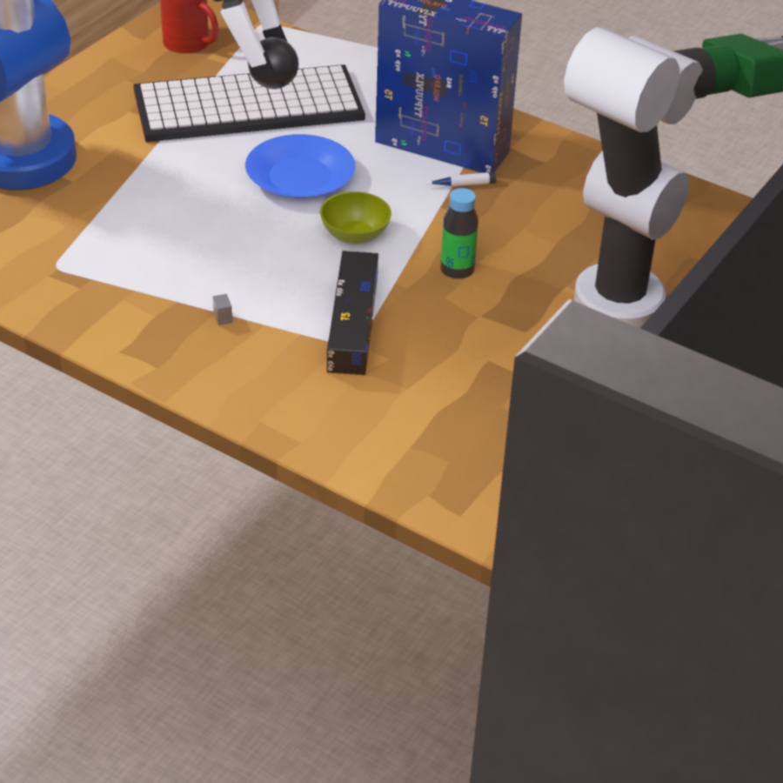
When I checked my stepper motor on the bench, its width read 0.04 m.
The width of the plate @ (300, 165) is 0.14 m.
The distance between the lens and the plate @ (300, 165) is 2.22 m.
